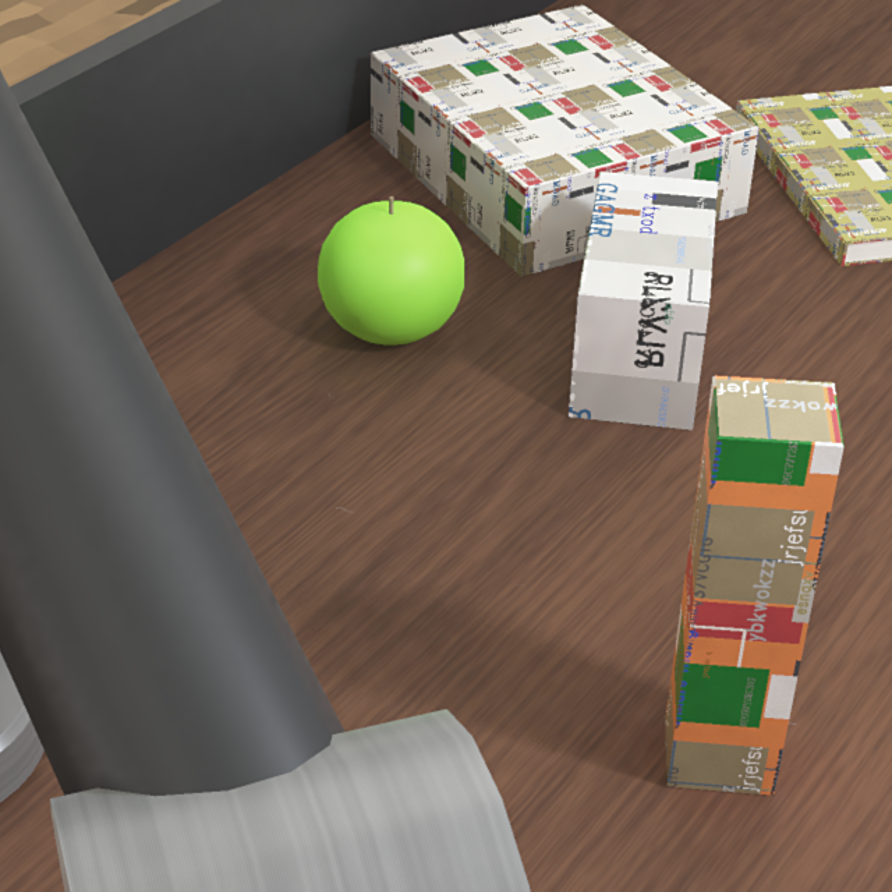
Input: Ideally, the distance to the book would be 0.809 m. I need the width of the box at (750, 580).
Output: 0.048 m
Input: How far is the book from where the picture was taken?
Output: 1.136 m
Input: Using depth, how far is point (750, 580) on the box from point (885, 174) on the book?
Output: 0.543 m
